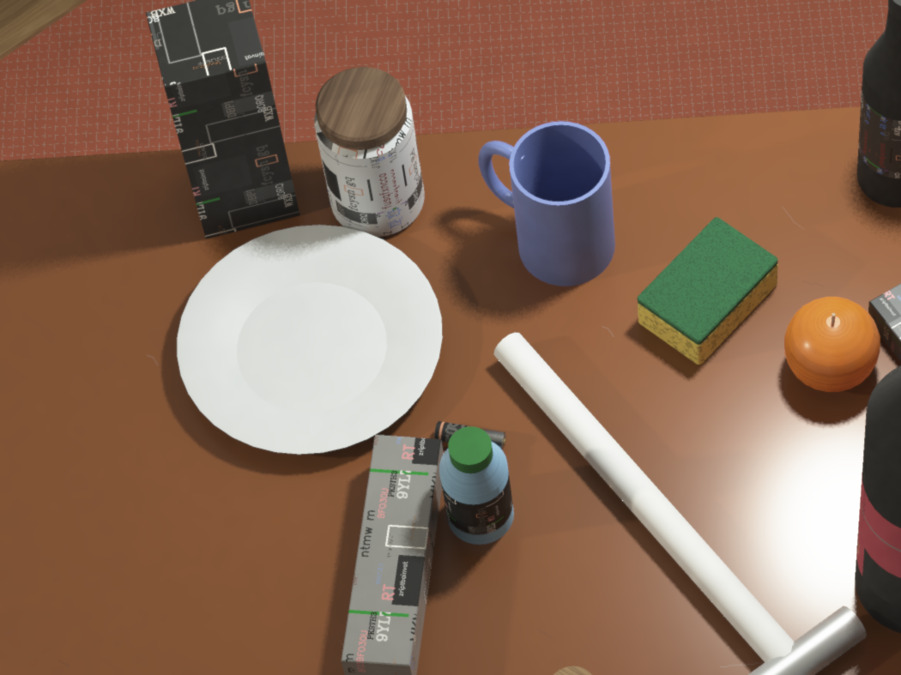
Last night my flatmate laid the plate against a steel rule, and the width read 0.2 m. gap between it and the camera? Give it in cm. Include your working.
Real size = 20.0 cm, as given
Endpoints: (178, 339), (441, 339)
Size in pixels = 441 − 178 = 263 px
Focal length ≈ 3140 px
Distance = focal length × real size / size in pixels = 3140 × 20.0 / 263 = 238.8 cm
